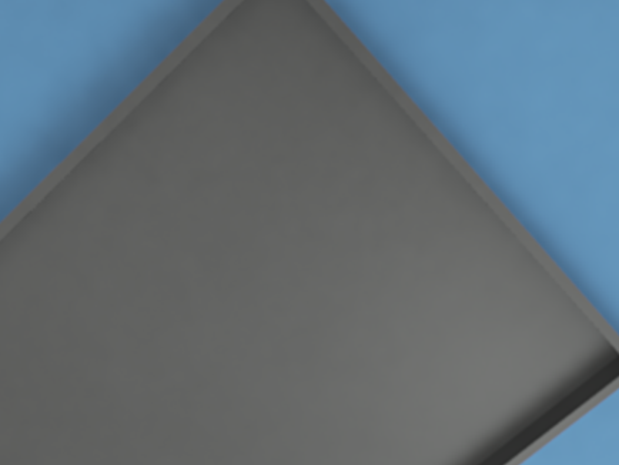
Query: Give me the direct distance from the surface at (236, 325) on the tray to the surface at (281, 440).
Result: 4.1 cm
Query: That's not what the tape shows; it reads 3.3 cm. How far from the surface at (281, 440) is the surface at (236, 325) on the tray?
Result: 3.3 cm
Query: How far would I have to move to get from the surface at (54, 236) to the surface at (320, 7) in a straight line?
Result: 7.7 cm
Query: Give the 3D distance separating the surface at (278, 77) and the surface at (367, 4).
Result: 2.4 cm
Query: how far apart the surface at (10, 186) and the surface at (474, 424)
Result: 12.3 cm
